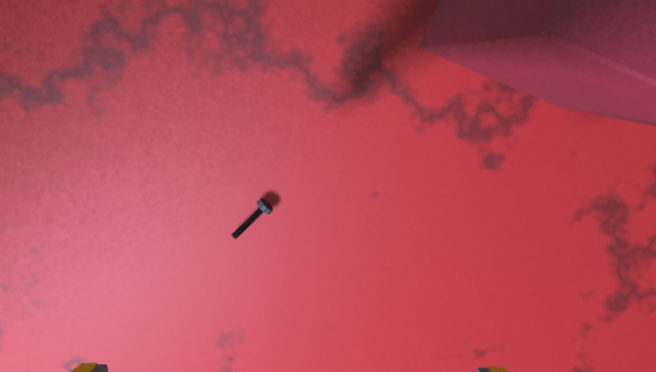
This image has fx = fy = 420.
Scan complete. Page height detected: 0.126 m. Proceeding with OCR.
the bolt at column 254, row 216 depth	0.17 m
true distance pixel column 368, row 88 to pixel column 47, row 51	0.123 m
